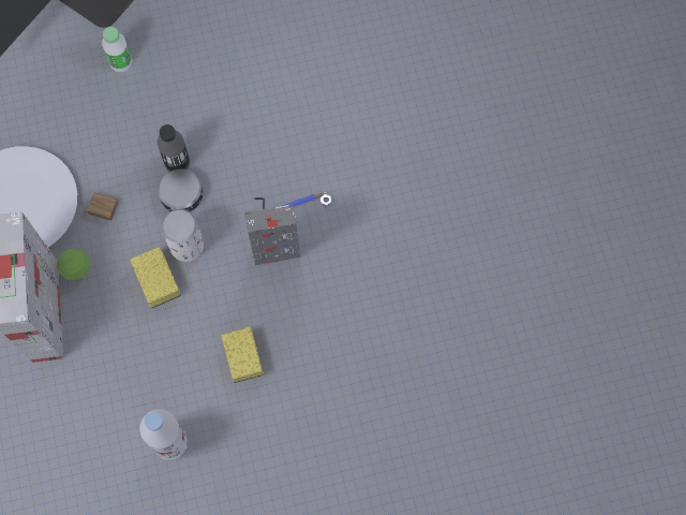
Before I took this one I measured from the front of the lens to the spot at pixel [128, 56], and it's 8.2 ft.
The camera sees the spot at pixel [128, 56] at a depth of 8.2 ft.
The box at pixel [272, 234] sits 7.4 ft from the camera.
